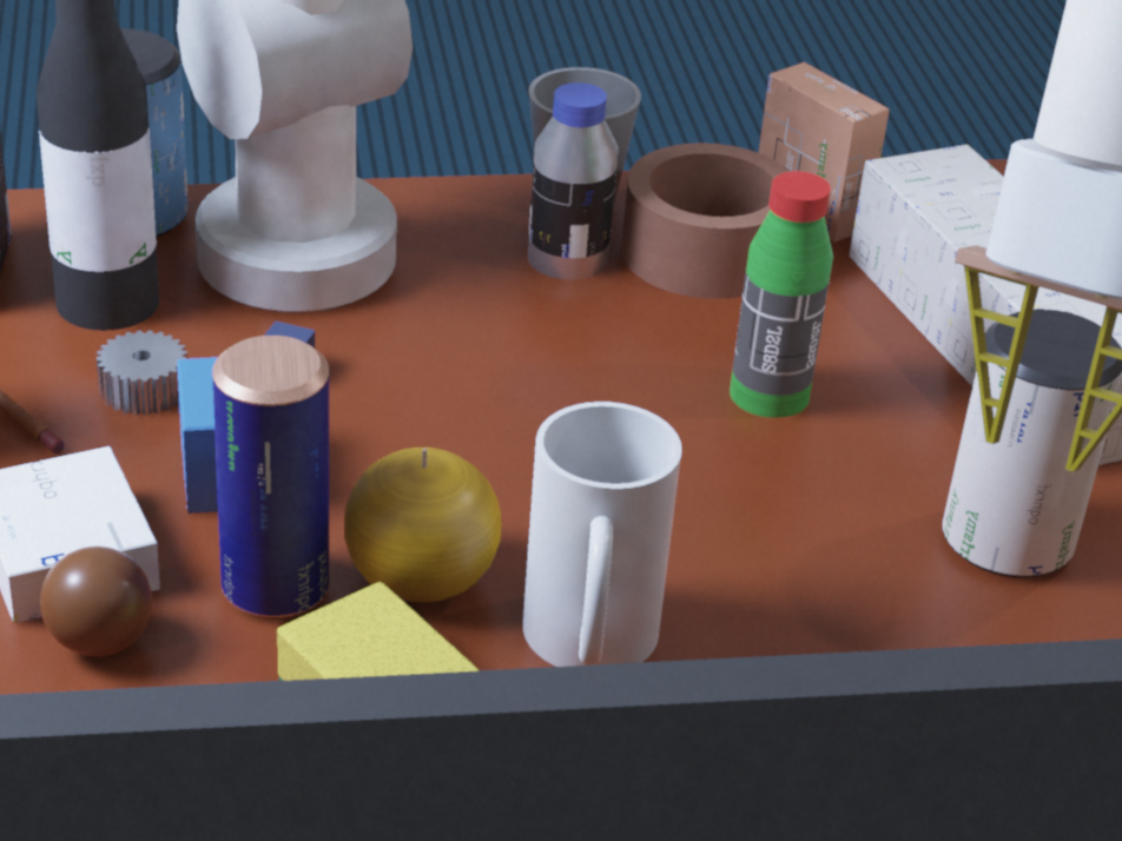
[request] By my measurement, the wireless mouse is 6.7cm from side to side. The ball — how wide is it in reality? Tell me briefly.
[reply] It's about 5.1cm across.
